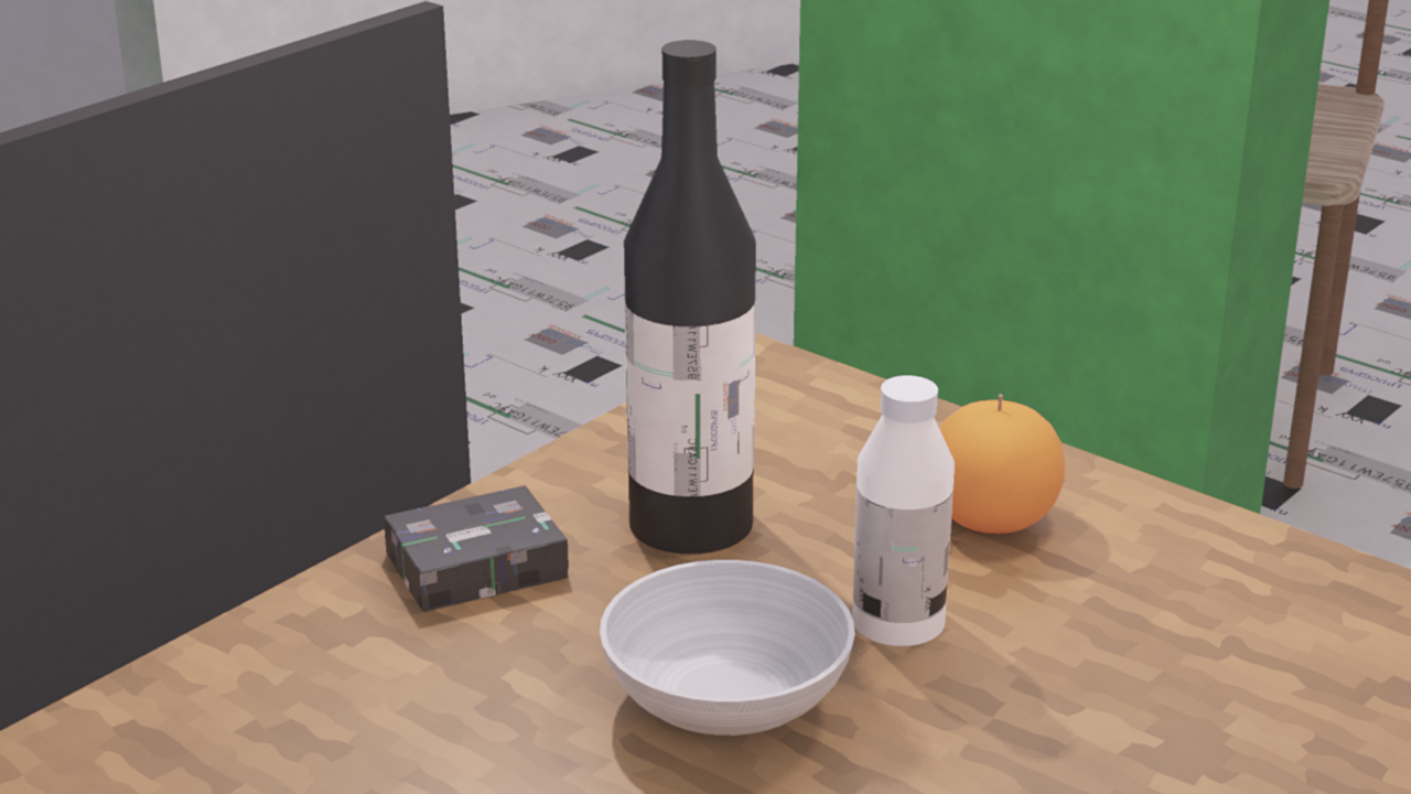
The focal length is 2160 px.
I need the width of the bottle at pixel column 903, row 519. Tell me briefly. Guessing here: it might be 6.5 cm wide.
Looks like 5.1 cm.
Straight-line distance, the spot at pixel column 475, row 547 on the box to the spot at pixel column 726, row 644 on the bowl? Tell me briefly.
16.2 cm
